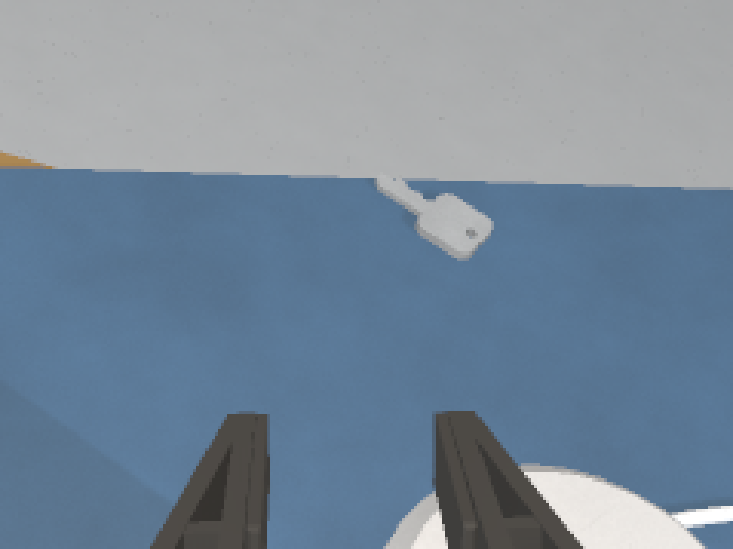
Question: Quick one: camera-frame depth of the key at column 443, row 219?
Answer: Somewhere near 17.6 in.

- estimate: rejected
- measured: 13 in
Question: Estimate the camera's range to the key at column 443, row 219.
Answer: Using the given value, 13 in.

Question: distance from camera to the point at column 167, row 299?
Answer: That's 11.7 in.

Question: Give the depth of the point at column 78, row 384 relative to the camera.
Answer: 10.9 in.

